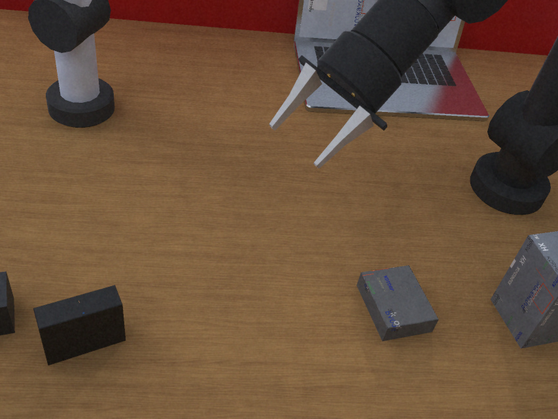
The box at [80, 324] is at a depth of 65.4 centimetres.
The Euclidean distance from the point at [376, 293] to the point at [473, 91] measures 57.7 centimetres.
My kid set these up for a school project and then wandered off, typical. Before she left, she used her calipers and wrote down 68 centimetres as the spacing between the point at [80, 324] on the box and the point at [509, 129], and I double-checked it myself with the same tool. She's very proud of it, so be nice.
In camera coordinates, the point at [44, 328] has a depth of 67 centimetres.
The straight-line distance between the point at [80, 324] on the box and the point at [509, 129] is 68 centimetres.
